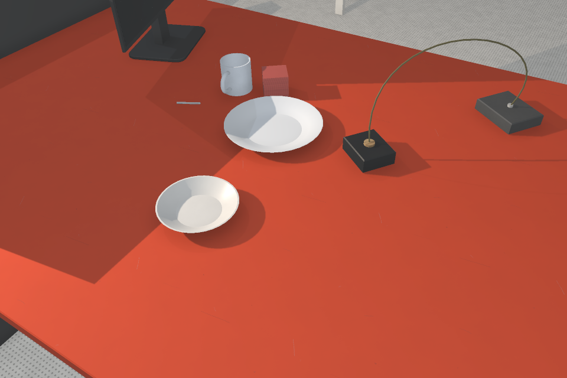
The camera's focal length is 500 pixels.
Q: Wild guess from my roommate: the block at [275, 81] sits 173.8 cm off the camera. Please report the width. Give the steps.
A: Depth ≈ 121.2 cm
Edges: (263, 82), (288, 80)
Apparent size = √((288 − 263)² + (82 − 80)²) = 25 px
True size = depth × apparent size / focal length = 121.2 × 25 / 500 = 6.1 cm
